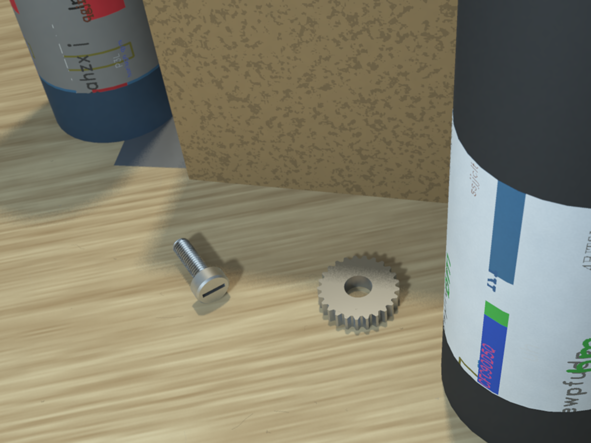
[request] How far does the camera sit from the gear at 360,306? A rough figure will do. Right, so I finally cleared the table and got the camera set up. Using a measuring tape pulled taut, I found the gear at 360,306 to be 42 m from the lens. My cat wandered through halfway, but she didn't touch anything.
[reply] 42 m can't be right. It looks like about 42 cm.
